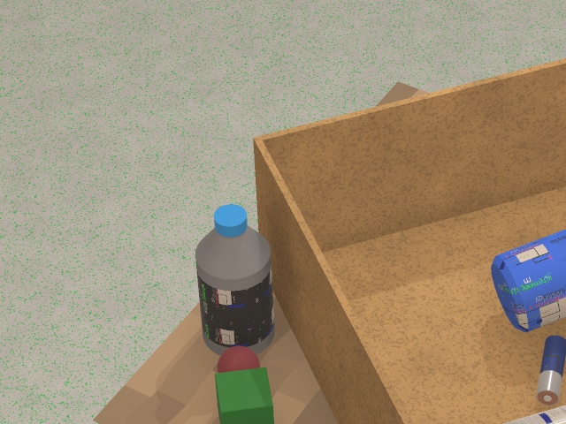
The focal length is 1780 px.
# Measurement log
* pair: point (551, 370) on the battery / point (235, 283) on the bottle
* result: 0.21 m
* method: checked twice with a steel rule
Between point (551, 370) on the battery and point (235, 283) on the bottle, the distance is 0.21 m.
